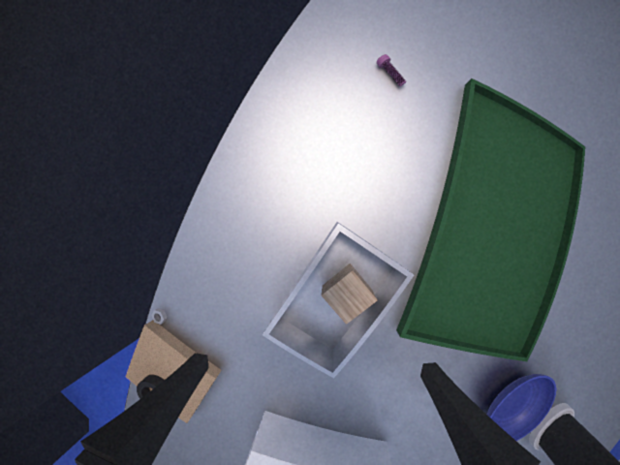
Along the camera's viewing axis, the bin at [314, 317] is 28.2 cm out.
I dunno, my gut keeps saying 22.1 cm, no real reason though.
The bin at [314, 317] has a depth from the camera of 28.2 cm.
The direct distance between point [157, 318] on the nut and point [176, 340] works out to 3.6 cm.
